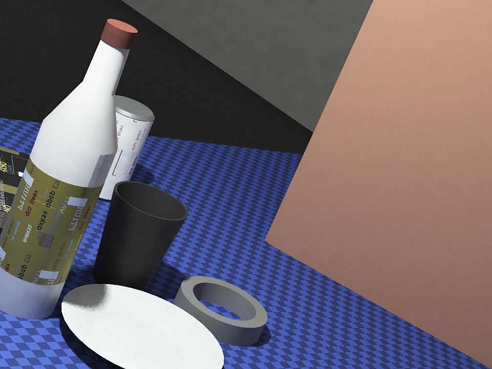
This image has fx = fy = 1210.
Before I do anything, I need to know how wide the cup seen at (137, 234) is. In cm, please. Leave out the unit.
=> 7.4
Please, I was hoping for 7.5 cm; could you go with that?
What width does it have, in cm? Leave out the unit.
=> 7.4
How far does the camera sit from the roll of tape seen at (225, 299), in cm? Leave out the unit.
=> 139.1
